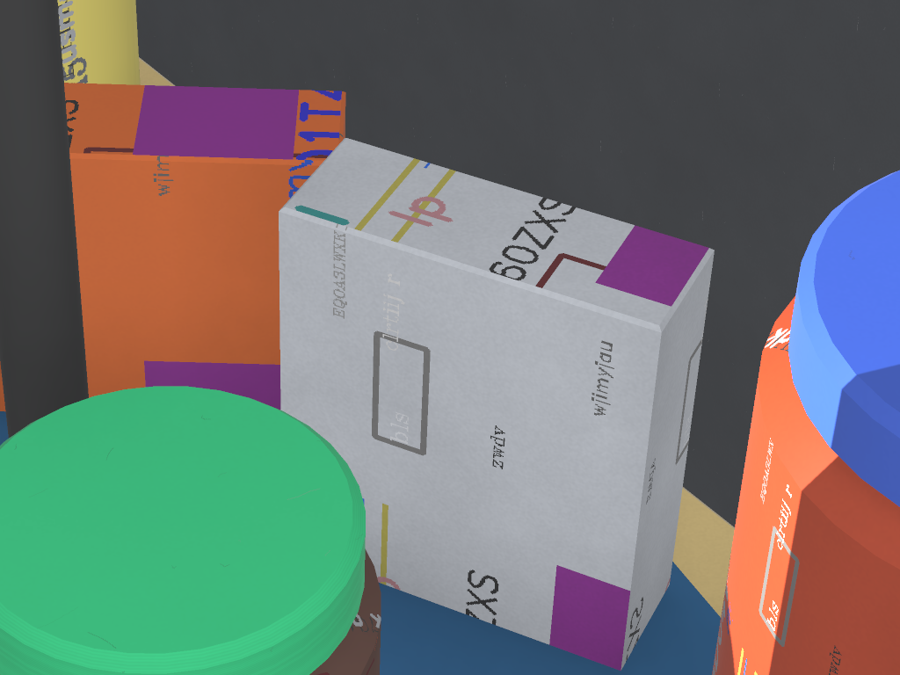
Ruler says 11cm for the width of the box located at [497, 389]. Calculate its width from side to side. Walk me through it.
Actual size ~ 11.0 cm (your figure)
Answer: 11.0 cm
